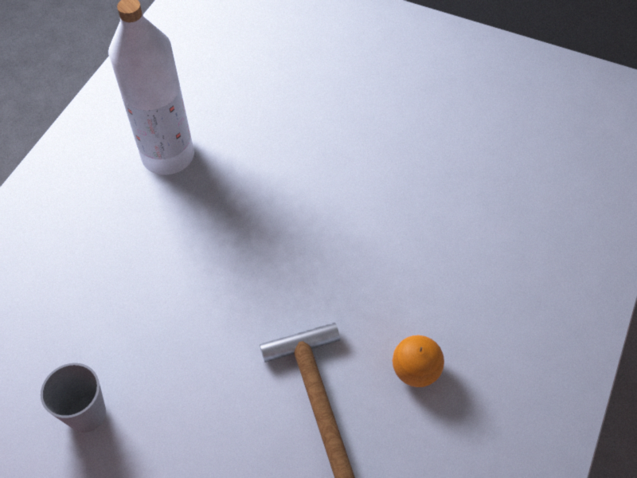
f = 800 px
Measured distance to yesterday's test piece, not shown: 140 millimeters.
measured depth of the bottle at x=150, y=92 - 1136 millimeters
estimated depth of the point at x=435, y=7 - 1498 millimeters
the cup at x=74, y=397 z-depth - 1075 millimeters
